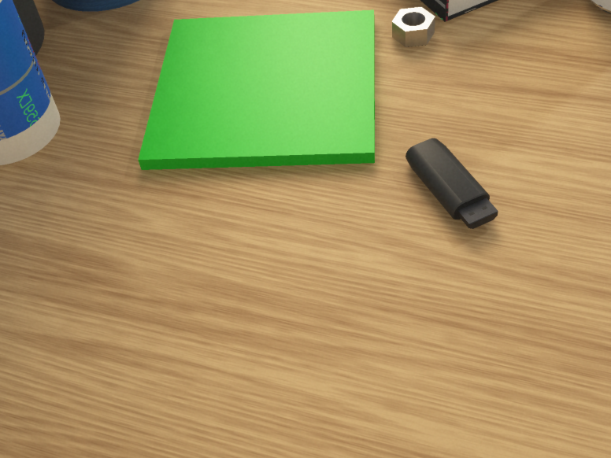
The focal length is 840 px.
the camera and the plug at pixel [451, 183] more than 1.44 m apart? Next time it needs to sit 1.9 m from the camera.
No.
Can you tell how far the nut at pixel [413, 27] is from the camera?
About 0.426 m.
